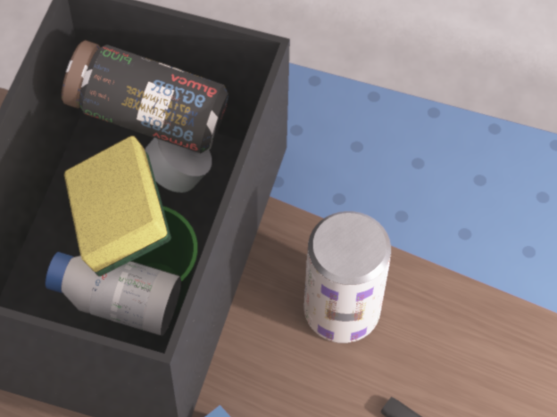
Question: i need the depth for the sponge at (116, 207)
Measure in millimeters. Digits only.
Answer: 1038

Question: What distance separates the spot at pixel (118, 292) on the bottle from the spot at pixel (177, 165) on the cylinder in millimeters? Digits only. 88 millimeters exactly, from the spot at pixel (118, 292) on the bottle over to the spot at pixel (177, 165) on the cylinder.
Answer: 88

